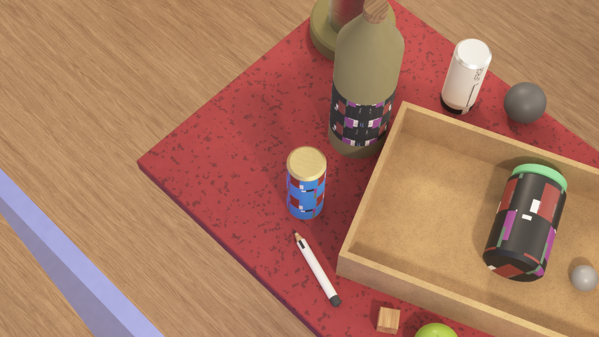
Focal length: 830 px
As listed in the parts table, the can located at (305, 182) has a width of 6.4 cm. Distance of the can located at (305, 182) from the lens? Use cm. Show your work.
Actual size ≈ 6.4 cm (given)
Edge pixels: (286, 182), (324, 182)
Apparent size = 324 − 286 = 38 px
Distance = focal length × actual size ÷ apparent size = 830 × 6.4 ÷ 38 = 139.8 cm
